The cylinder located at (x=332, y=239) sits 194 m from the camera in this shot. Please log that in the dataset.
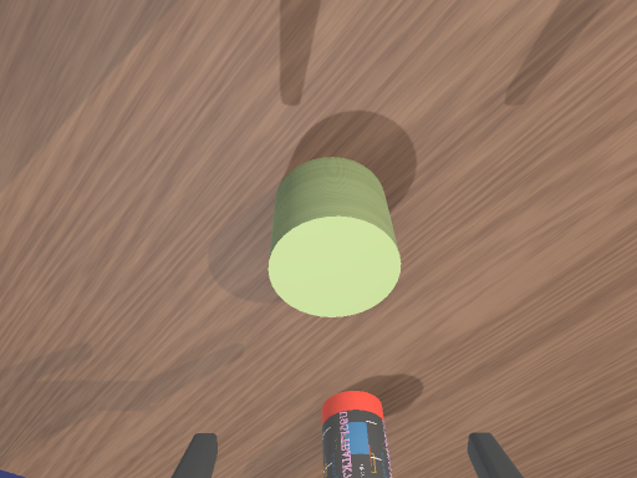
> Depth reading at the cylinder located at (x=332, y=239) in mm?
194 m can't be right. It looks like about 194 millimetres.
